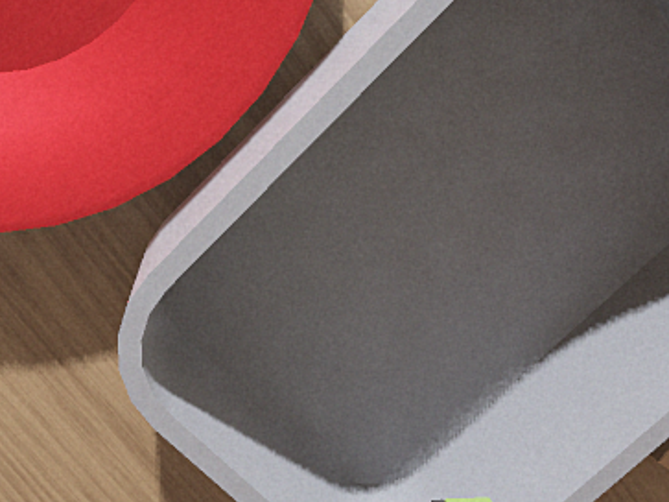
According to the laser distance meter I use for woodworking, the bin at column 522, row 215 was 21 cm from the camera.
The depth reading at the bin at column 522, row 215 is 21 cm.
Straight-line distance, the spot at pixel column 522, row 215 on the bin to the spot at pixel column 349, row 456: 7 cm.
